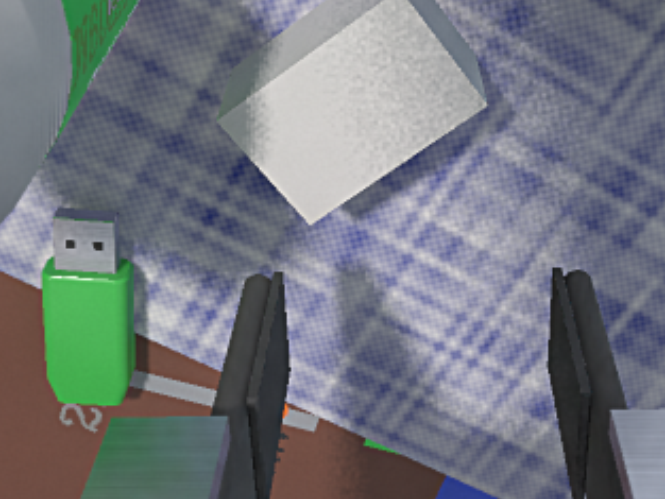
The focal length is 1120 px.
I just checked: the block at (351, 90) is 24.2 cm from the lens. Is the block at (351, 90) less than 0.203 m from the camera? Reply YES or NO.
NO.
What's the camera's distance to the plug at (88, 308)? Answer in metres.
0.296 m.
